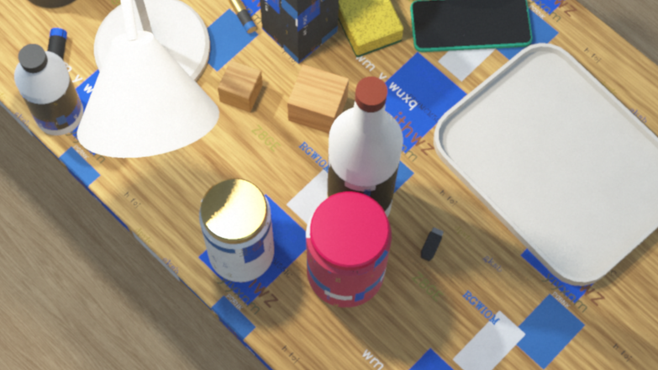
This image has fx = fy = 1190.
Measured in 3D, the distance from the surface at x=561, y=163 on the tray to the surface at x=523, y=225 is 3.6 in.
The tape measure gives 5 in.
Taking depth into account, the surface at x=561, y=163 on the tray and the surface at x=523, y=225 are 5 in apart.
